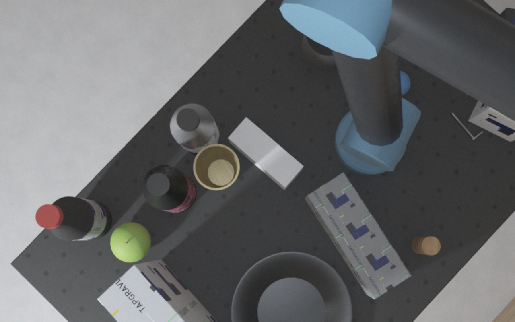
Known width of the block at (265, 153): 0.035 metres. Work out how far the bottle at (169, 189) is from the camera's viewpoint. It's 0.769 metres away.
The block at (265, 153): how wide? 0.035 metres wide.
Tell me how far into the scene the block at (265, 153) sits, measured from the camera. The depth is 0.865 metres.
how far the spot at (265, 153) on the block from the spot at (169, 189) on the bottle I get 0.145 metres.
